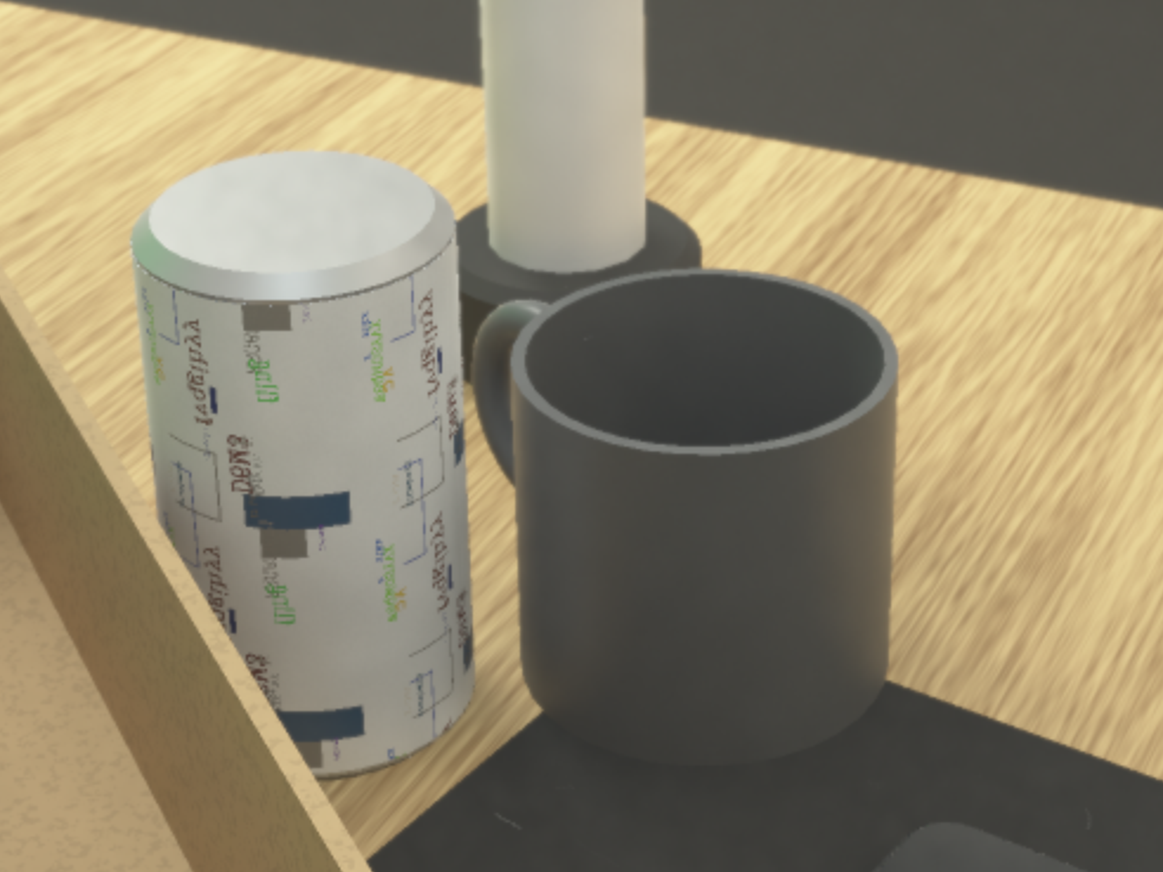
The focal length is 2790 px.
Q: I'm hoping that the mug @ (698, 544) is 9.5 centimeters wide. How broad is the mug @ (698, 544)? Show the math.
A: Distance ≈ 60.2 cm
Edges: (516, 517), (892, 517)
Apparent span = 892 − 516 = 376 px
Physical span = distance × apparent span / focal length = 60.2 × 376 / 2790 = 8.1 cm
